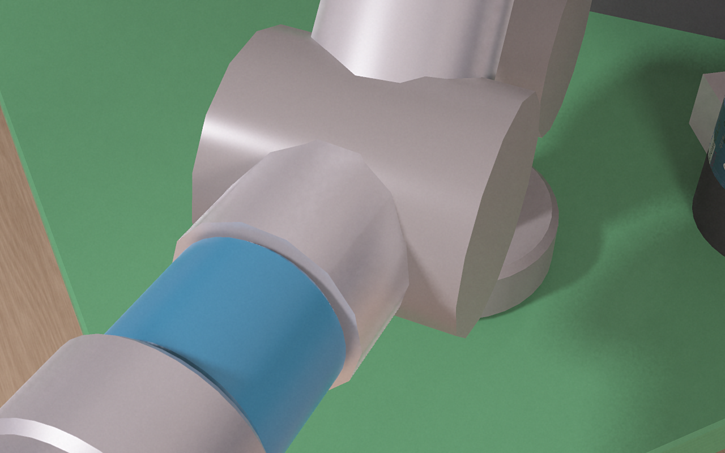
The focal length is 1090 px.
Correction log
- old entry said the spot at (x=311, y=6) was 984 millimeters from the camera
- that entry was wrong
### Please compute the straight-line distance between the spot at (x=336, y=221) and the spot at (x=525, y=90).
It comes to 81 millimeters.

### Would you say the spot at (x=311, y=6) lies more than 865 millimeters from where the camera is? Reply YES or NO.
NO.

